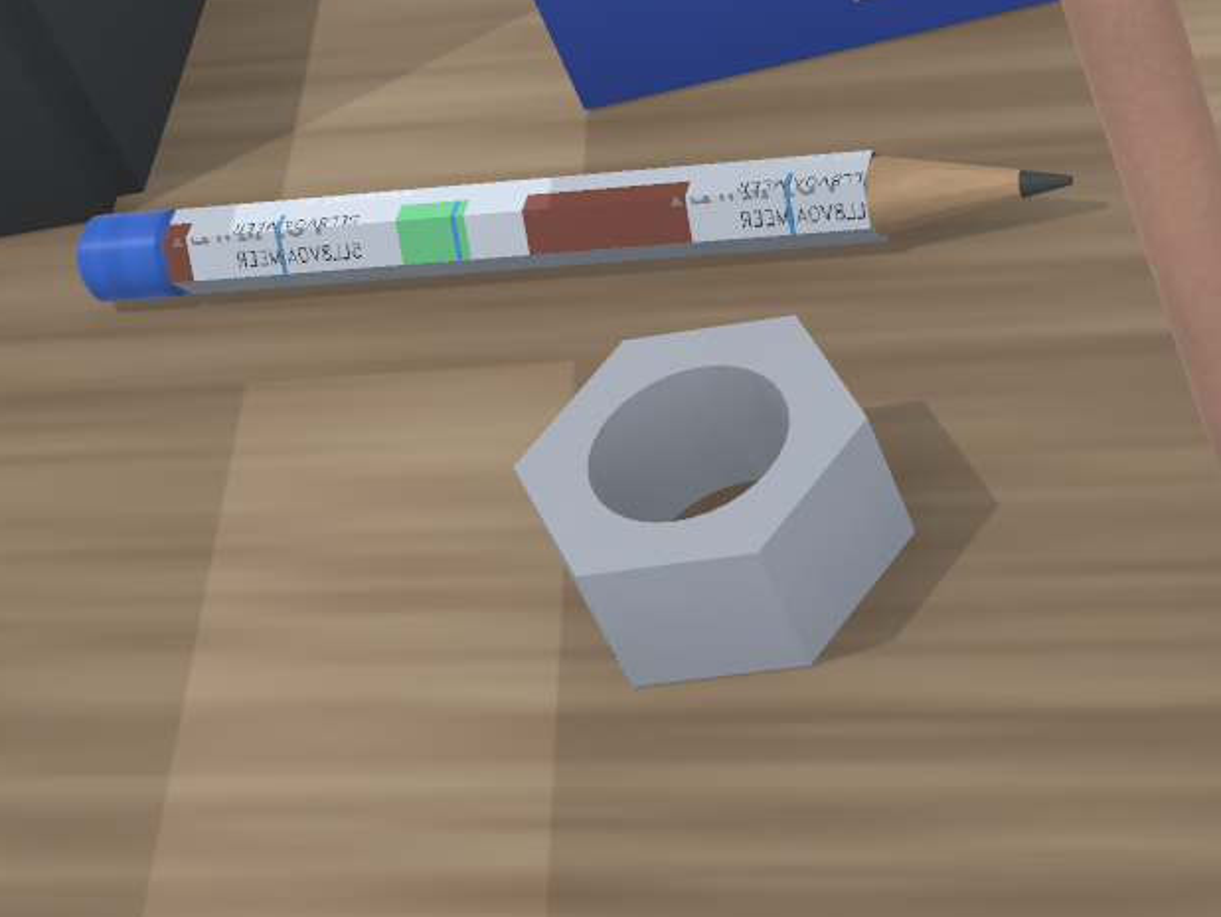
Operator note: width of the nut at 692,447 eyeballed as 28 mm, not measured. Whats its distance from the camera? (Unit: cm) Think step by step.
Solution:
True size ~ 3.2 cm
Endpoints: (574, 579), (868, 420)
Size in the image = sqrt((868 - 574)**2 + (579 - 420)**2) = 334 px
Focal length ~ 3700 px
Depth = focal length * true size / size in the image = 3700 * 3.2 / 334 = 35.4 cm
